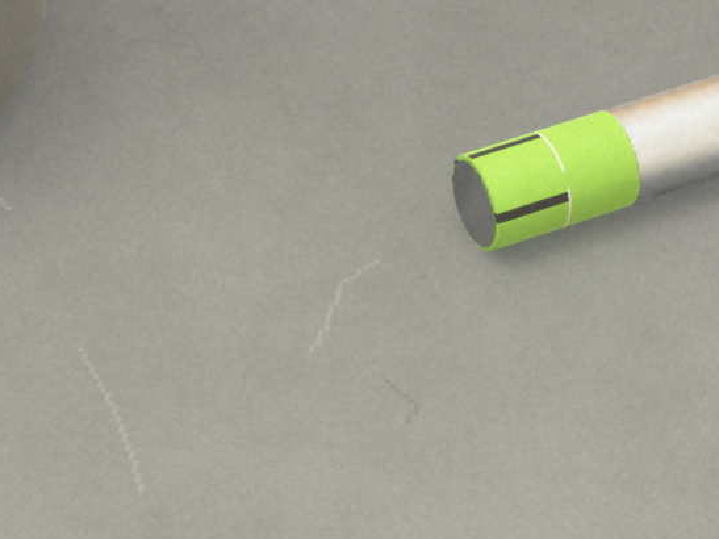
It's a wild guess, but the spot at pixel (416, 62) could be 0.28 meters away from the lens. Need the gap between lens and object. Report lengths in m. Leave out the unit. 0.48
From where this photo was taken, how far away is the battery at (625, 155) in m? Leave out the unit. 0.45
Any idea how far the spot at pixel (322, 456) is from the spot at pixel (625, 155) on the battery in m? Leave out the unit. 0.06
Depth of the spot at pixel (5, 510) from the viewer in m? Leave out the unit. 0.42
